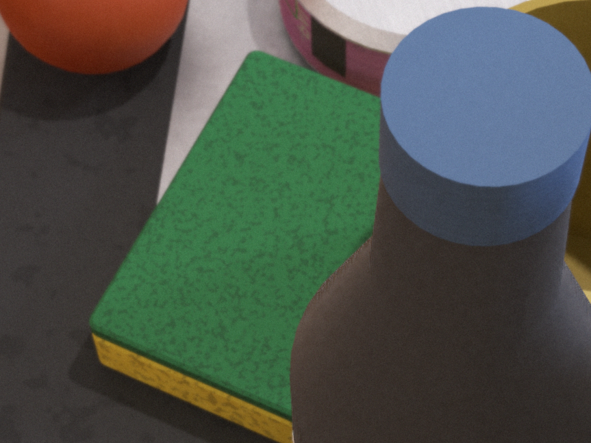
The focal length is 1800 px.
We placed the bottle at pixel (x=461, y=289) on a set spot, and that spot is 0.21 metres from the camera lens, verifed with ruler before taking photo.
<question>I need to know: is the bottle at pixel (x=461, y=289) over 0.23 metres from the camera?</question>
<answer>no</answer>
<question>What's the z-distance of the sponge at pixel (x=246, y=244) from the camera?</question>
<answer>roughly 0.367 metres</answer>
